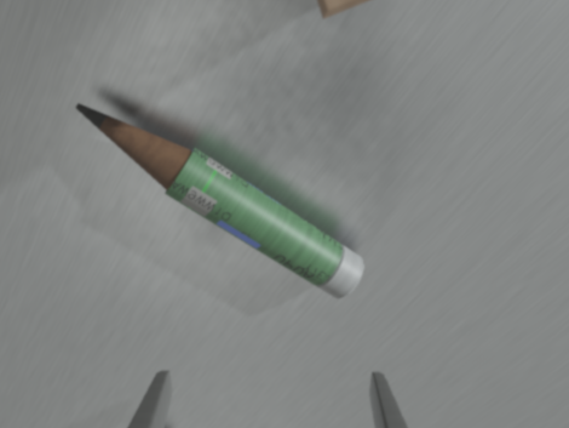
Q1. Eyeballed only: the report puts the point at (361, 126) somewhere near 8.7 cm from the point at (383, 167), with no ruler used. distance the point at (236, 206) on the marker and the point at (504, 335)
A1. 12.1 cm

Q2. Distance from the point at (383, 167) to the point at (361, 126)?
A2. 1.6 cm

